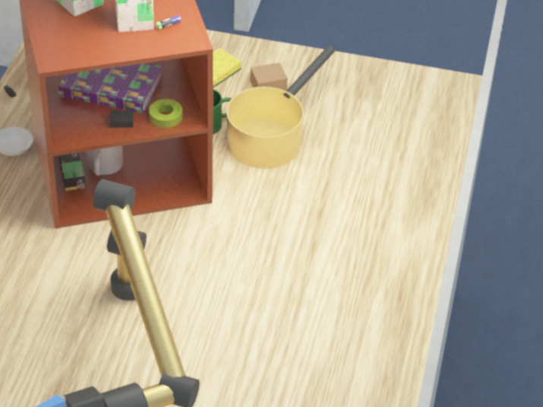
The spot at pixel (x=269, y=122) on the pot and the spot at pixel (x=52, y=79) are 0.52 metres apart.
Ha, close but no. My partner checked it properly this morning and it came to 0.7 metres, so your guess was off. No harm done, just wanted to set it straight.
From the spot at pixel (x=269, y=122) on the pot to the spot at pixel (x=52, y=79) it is 0.7 metres.
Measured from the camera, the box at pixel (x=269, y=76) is 4.52 metres away.
